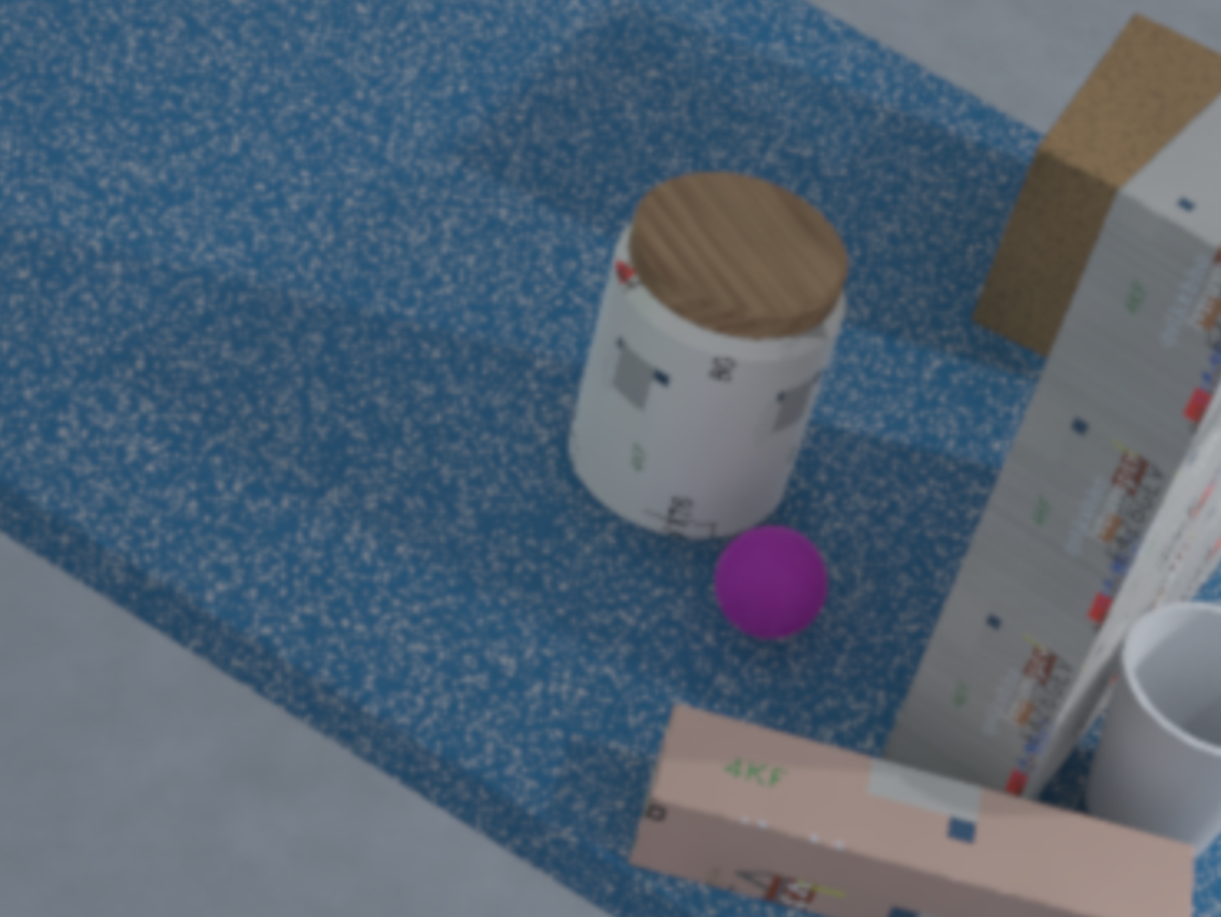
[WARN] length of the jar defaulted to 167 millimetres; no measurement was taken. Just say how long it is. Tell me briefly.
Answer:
It comes to about 138 millimetres.
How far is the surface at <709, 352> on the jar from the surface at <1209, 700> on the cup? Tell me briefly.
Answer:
The distance is about 229 millimetres.
